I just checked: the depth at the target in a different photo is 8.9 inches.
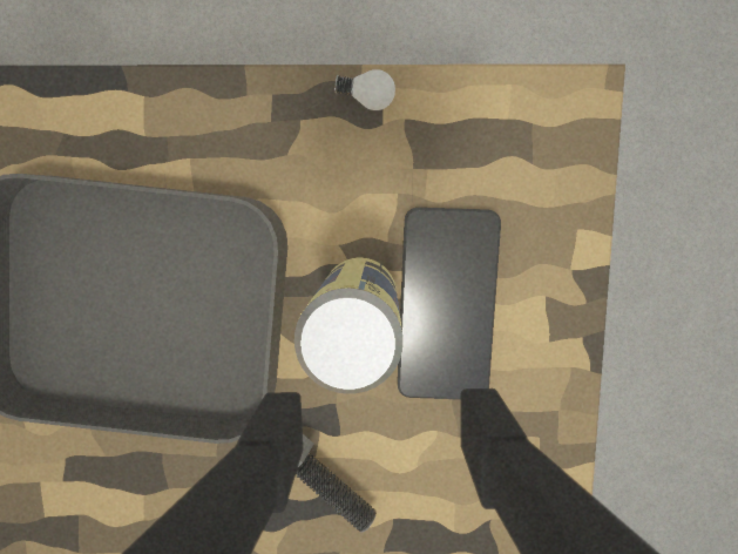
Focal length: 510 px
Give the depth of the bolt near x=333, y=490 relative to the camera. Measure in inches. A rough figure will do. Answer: It's 15 inches away.
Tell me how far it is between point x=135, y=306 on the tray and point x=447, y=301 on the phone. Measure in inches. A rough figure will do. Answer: That's roughly 9 inches.
